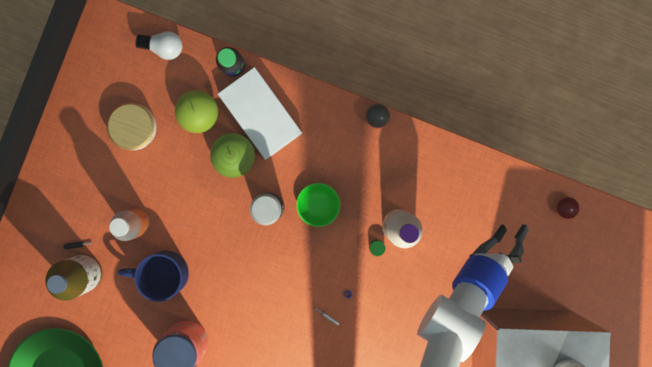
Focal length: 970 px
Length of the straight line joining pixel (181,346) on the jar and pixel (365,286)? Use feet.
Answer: around 1.2 feet
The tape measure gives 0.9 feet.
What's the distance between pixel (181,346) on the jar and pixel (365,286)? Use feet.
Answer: 0.9 feet
